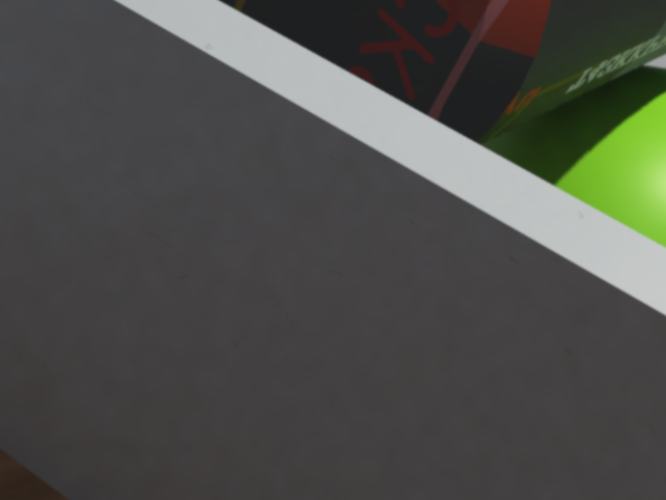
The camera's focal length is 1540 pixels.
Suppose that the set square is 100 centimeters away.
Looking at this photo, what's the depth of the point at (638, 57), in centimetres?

25 centimeters

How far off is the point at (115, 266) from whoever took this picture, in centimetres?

23 centimeters

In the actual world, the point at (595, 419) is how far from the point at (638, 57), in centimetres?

10 centimeters

